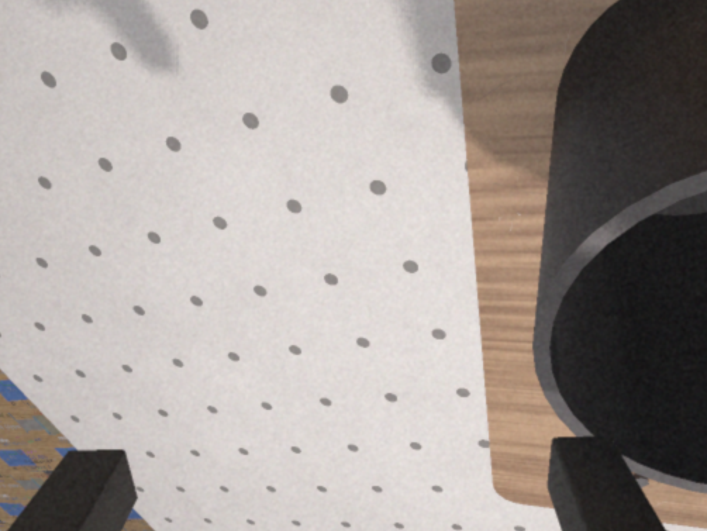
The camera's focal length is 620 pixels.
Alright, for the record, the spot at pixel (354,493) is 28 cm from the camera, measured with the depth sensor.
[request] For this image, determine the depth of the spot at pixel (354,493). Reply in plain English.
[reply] Based on your figure, 28 cm.
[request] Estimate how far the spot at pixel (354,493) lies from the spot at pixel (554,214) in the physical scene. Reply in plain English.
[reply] It comes to 22 cm.
